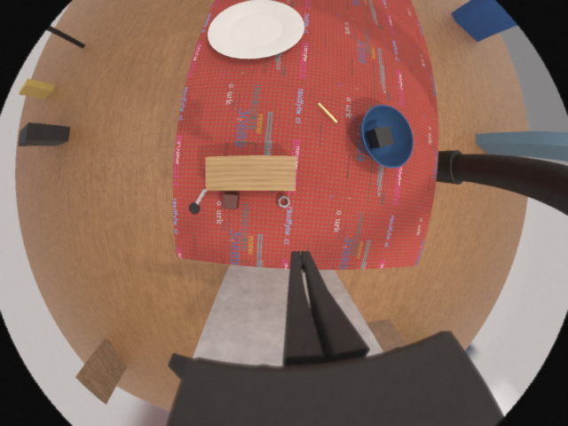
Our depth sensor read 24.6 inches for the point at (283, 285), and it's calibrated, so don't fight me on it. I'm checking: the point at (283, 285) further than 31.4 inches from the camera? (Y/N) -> N
